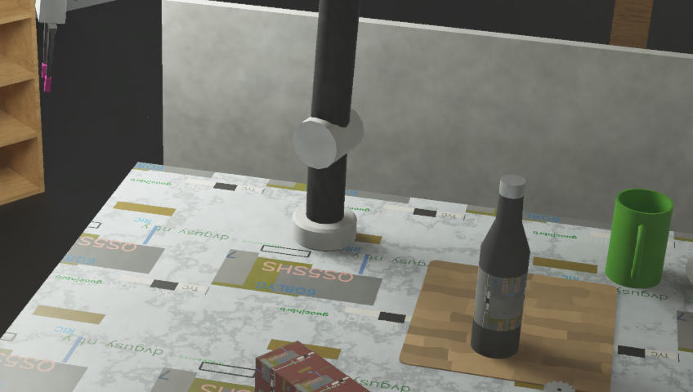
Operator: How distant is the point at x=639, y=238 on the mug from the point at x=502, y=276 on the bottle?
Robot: 0.3 m
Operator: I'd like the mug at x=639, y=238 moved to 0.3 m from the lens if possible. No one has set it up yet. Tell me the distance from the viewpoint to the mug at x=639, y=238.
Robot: 1.8 m
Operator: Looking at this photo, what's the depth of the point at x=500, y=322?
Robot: 1.7 m
